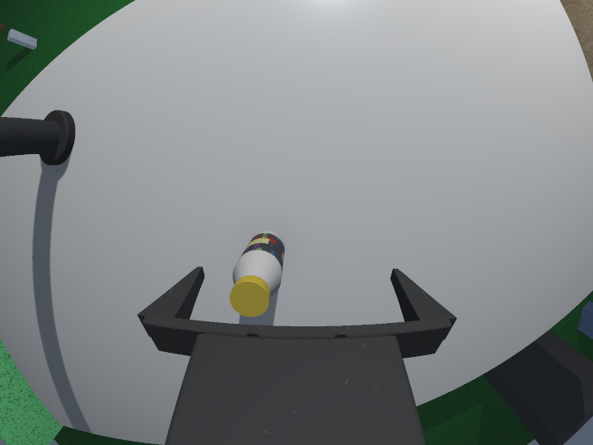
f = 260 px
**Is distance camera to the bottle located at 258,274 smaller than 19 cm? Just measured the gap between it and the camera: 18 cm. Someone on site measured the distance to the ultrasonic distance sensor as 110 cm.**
Yes.

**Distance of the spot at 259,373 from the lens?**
6.8 cm.

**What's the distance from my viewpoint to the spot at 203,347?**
7.5 cm.

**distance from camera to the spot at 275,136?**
26.6 cm.

